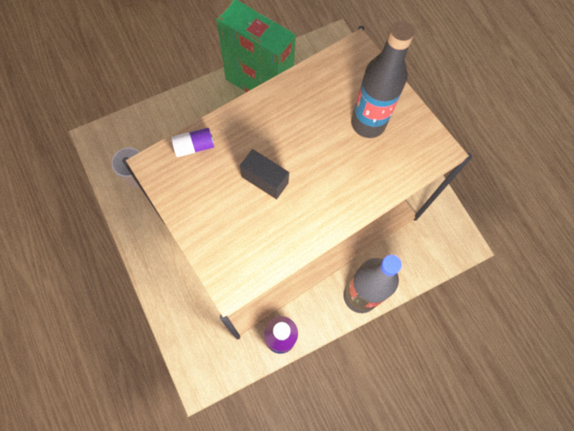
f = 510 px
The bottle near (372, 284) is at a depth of 87.6 cm.
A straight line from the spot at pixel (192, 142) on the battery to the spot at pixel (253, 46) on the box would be 34.9 cm long.
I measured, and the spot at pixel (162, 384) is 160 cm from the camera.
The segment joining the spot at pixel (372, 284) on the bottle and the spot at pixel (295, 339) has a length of 18.6 cm.
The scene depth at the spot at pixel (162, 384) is 160 cm.
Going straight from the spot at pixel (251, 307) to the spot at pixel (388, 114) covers 49.7 cm.
